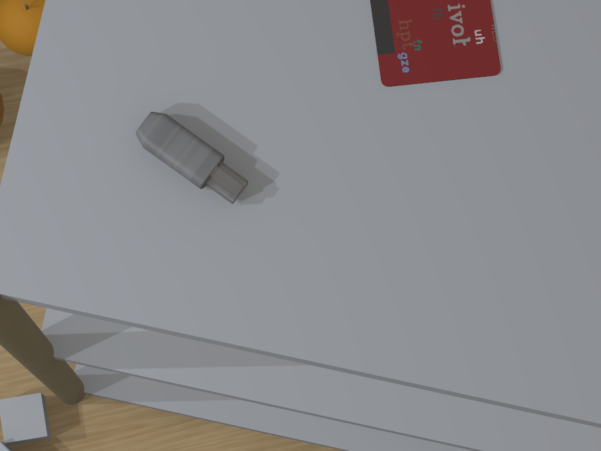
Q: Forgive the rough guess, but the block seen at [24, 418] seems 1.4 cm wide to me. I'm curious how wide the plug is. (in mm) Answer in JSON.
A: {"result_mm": 18}
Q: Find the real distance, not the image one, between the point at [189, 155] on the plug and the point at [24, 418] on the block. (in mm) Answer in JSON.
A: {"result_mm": 561}
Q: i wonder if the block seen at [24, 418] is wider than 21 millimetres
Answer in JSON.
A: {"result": true}
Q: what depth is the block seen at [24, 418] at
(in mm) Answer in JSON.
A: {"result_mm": 1204}
